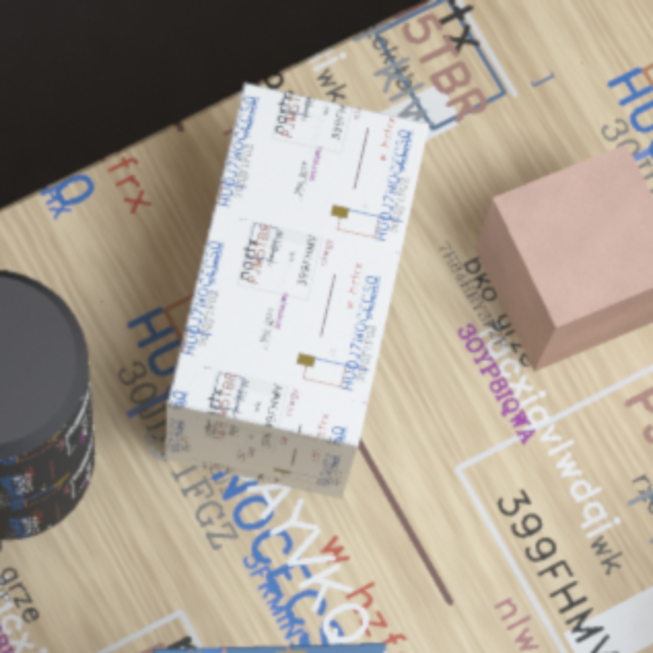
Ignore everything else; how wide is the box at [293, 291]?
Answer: Close to 67 mm.
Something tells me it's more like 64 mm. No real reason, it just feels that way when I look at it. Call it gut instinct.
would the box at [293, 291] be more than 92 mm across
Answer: no
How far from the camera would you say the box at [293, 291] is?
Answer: That's 899 mm.
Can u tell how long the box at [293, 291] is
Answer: 139 mm or so.
